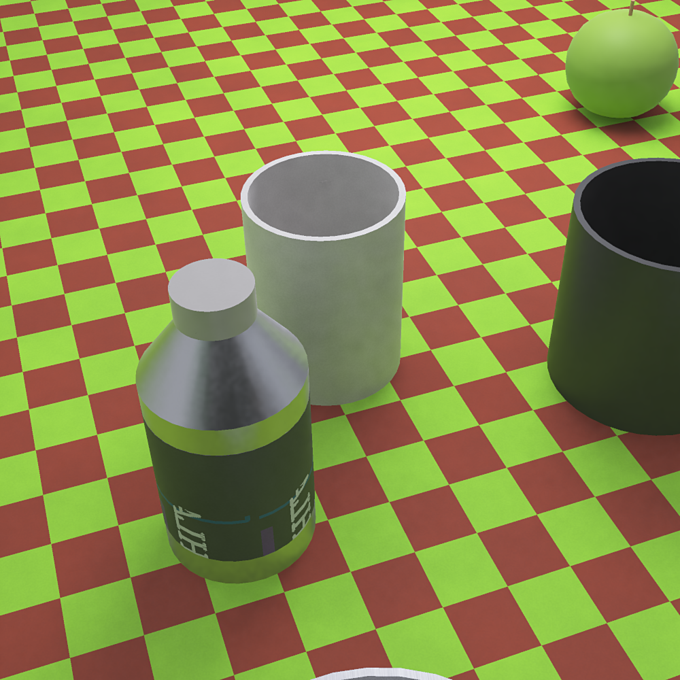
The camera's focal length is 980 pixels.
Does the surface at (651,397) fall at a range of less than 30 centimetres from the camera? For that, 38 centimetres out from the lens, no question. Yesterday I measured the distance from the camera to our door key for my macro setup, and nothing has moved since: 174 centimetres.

no

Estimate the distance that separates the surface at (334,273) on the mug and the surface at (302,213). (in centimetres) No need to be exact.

6 centimetres

